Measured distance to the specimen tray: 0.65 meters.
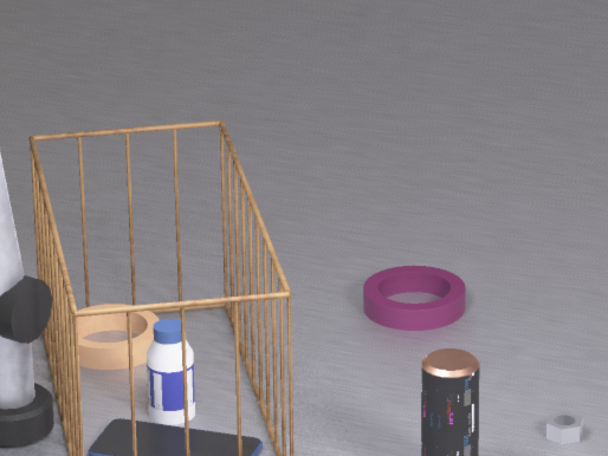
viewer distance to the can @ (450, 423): 2.82 meters
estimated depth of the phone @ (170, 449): 2.94 meters
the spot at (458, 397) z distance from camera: 2.81 meters
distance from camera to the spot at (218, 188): 3.51 meters
